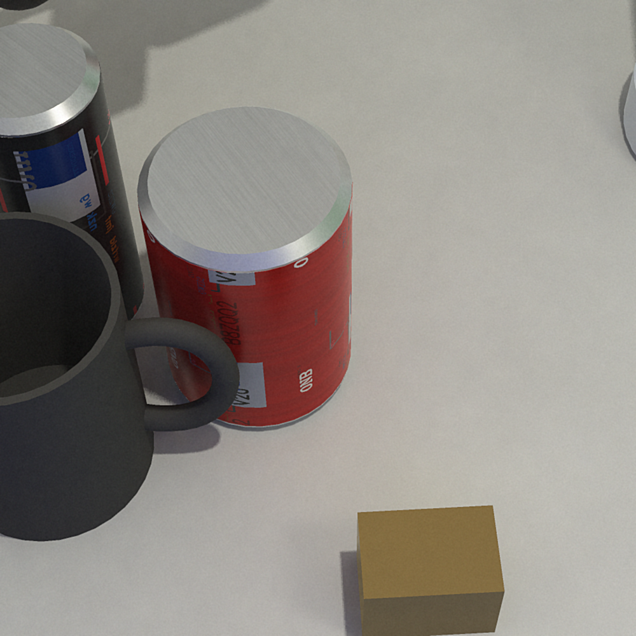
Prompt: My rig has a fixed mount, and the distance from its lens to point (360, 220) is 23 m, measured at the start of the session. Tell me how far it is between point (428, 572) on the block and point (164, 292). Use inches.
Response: 5 in

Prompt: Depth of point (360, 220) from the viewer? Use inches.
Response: That 23 m doesn't fit this picture. I'd estimate 23 in.

